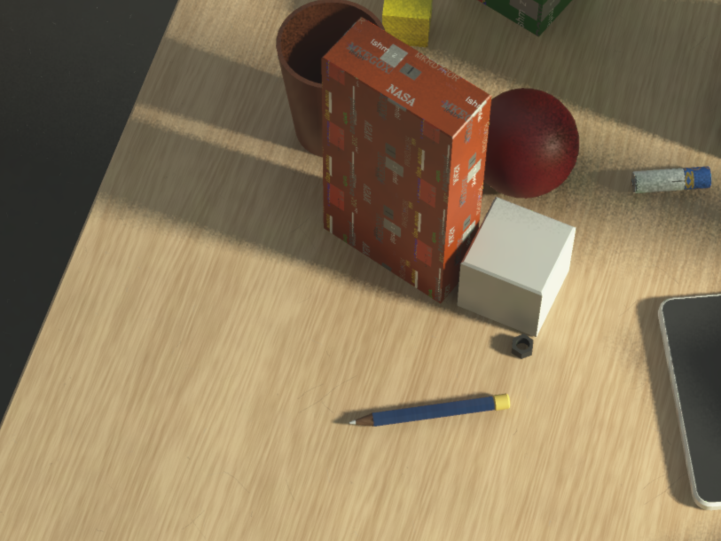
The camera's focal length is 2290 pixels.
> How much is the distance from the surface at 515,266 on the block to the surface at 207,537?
0.25 meters.
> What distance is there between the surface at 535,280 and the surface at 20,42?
1.4 meters.
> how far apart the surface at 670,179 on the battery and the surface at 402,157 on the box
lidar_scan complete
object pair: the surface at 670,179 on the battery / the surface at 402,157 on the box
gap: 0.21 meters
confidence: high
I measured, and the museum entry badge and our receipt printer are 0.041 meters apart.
0.21 meters.
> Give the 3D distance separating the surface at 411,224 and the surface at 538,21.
0.21 meters.
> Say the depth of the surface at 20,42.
2.49 meters.
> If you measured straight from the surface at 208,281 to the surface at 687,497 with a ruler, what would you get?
0.31 meters.
